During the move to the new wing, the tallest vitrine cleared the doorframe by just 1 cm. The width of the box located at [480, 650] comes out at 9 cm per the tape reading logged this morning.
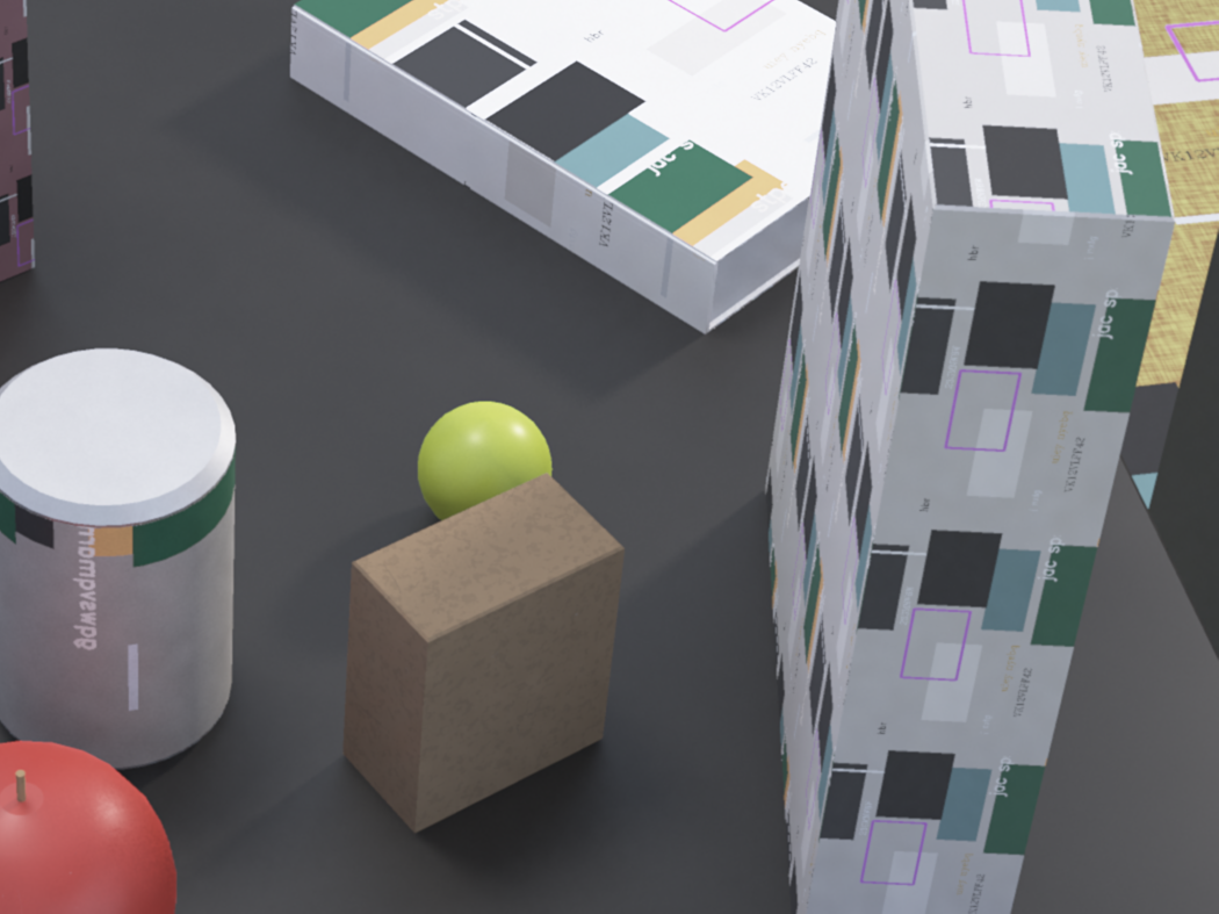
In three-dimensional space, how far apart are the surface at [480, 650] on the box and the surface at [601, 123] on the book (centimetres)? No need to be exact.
~29 cm
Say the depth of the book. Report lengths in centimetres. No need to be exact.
~126 cm
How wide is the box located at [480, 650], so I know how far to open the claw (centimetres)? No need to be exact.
9 cm
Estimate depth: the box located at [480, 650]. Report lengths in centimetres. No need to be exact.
~103 cm
